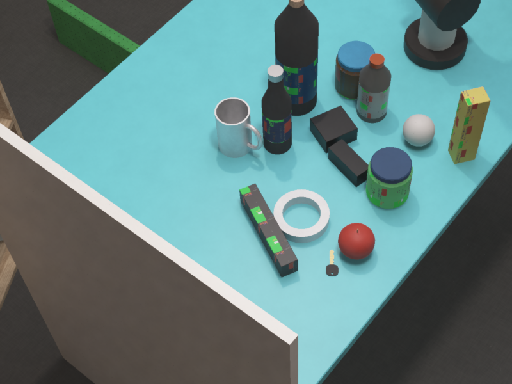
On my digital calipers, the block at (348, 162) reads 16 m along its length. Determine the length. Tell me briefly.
About 0.1 m, going by the photo. Is 16 m a typo?
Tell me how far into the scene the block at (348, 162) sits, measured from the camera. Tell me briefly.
That's 1.9 m.
